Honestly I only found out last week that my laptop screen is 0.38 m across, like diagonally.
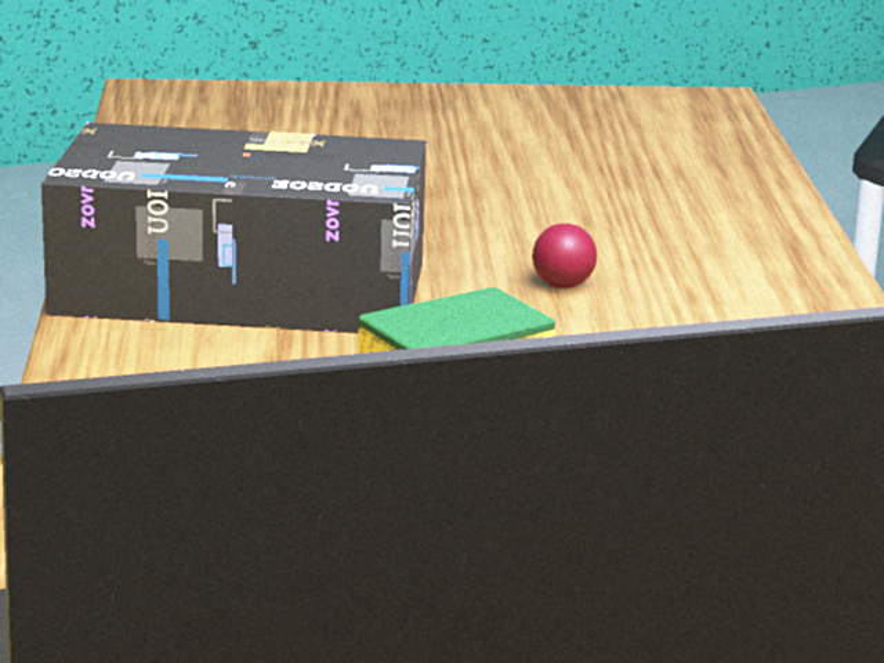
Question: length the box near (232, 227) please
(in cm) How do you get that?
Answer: Depth ≈ 131.6 cm
Edges: (43, 218), (423, 238)
Span in the image = √((423 − 43)² + (238 − 218)²) = 381 px
Focal length ≈ 2250 px
True span = depth × span in the image ÷ focal length = 131.6 × 381 ÷ 2250 = 22.3 cm
